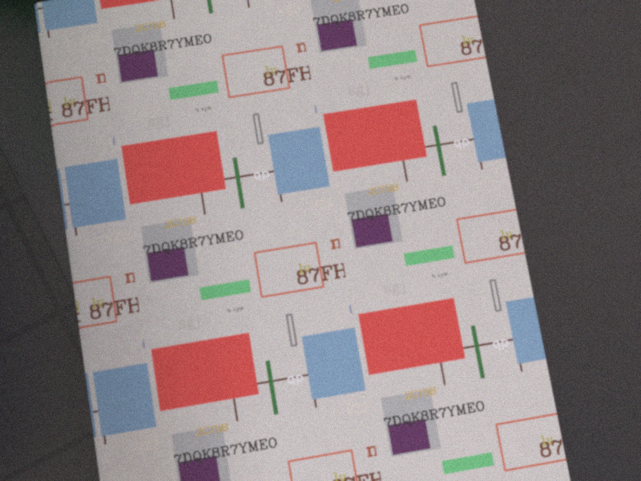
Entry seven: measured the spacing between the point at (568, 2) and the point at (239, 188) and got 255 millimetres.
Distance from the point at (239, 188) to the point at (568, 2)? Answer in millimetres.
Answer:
255 millimetres.
